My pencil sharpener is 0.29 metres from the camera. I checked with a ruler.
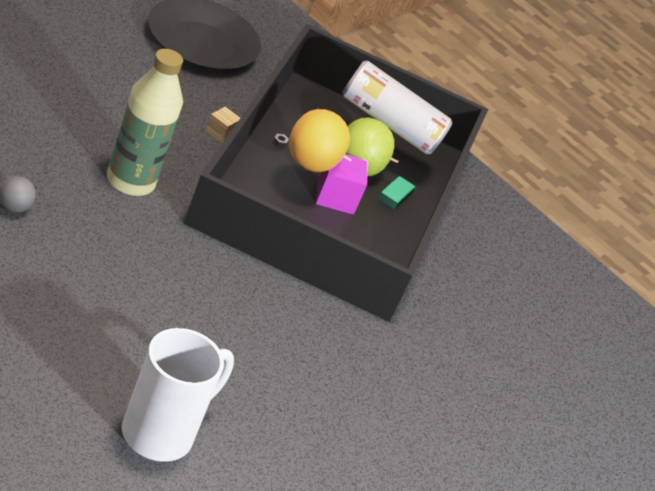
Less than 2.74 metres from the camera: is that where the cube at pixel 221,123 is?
Yes.
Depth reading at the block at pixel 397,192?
About 1.96 metres.
